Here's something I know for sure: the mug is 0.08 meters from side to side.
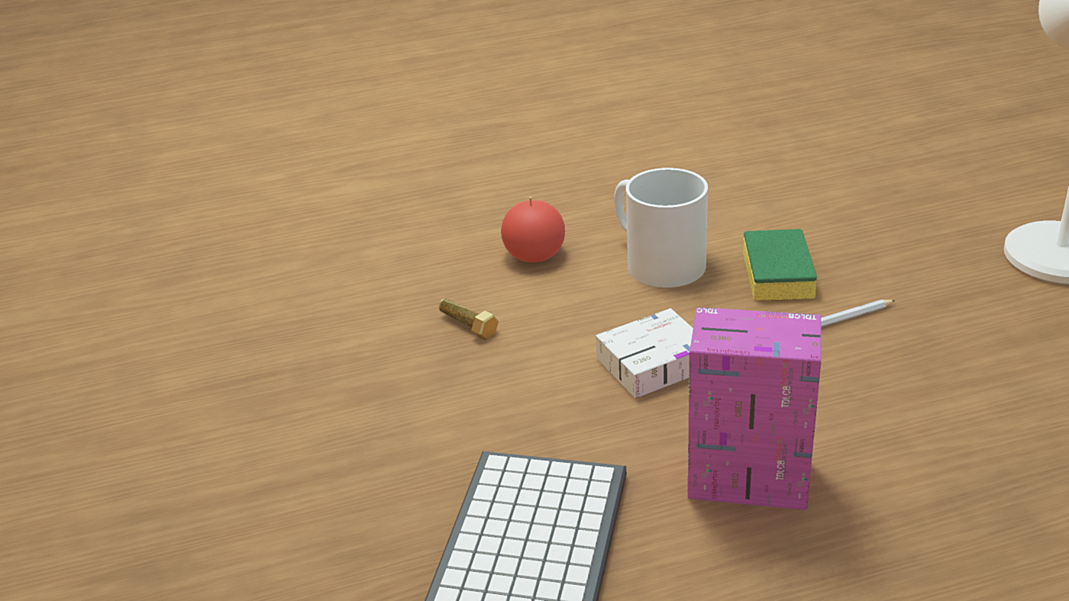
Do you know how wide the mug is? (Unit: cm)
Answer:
8 centimetres
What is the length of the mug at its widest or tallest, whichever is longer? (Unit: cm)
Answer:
around 11.8 centimetres
